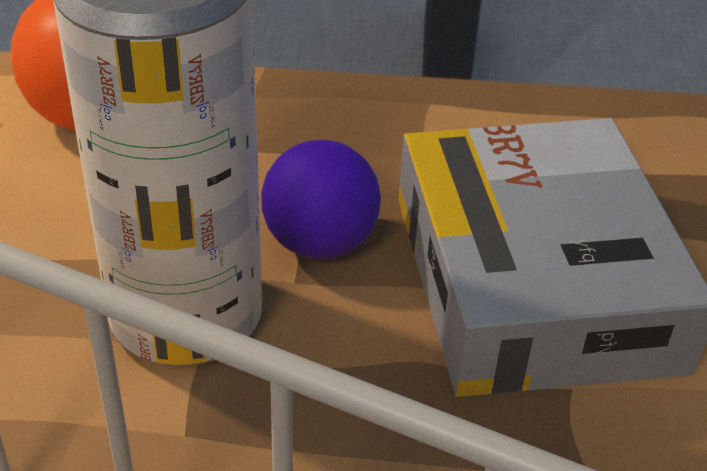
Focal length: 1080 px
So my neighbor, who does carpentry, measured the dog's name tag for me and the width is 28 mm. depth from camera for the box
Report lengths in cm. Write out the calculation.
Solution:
Physical size ≈ 8.7 cm
Endpoints: (418, 266), (683, 241)
Size in pixels = √((683 − 418)² + (266 − 241)²) = 266 px
Depth = focal length × physical size / size in pixels = 1080 × 8.7 / 266 = 35.3 cm
